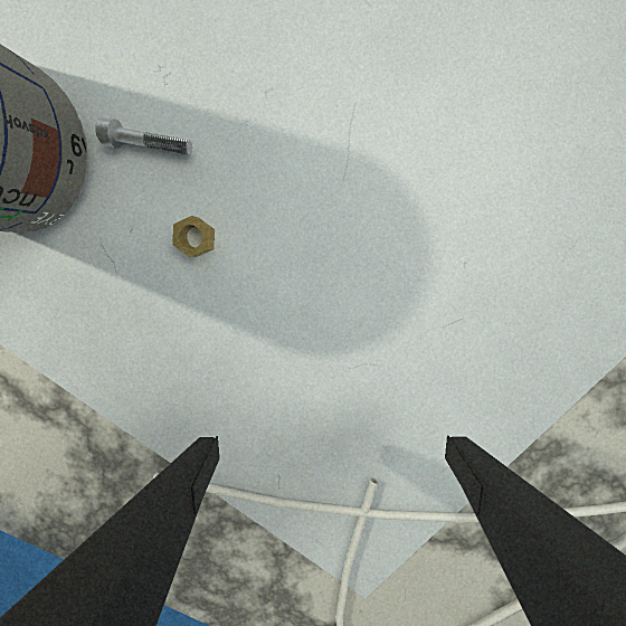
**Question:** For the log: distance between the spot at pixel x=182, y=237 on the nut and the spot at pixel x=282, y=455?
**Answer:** 0.123 meters.

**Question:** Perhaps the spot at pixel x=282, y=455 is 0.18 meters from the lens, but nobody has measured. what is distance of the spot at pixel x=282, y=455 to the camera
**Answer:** 0.174 meters.

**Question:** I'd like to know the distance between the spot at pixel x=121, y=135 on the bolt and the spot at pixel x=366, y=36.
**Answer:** 0.111 meters.

